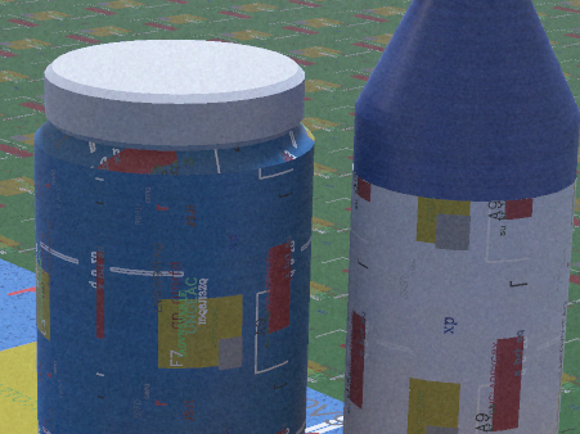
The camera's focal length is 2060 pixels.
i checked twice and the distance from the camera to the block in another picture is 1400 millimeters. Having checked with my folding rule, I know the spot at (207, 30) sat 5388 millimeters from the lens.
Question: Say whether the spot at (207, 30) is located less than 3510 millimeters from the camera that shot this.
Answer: No.

